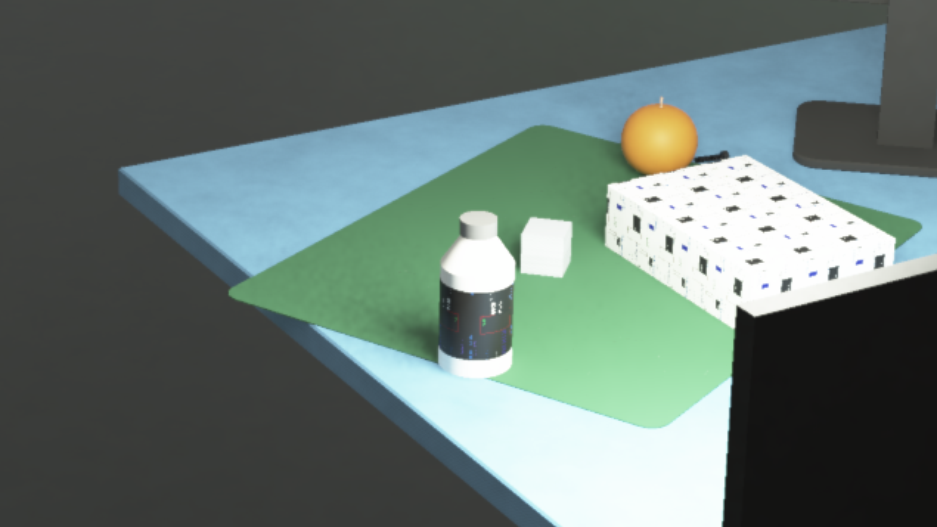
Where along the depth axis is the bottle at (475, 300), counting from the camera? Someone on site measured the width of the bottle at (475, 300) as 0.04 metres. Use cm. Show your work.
Actual span = 4.0 cm, as given
Opposite edges: (441, 293), (513, 295)
Span in pixels = sqrt((513 - 441)^2 + (295 - 293)^2) = 72 px
Focal length ≈ 2650 px
Depth = focal length * actual span / span in pixels = 2650 * 4.0 / 72 = 147.2 cm
